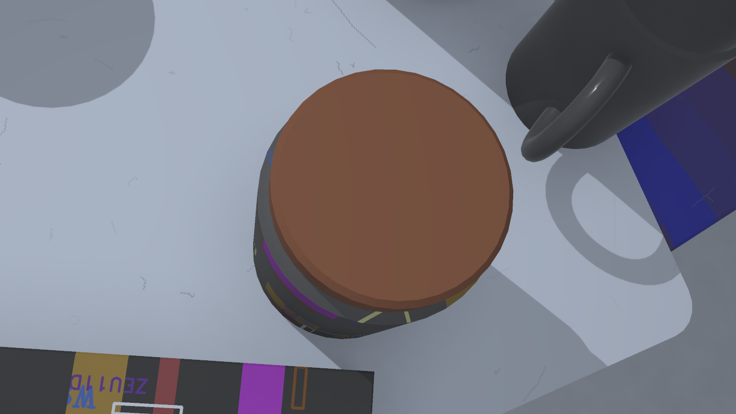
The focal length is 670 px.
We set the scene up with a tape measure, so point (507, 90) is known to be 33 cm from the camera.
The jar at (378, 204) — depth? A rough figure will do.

approx. 19 cm

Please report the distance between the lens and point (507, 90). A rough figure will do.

33 cm

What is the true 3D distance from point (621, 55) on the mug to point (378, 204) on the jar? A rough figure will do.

approx. 12 cm

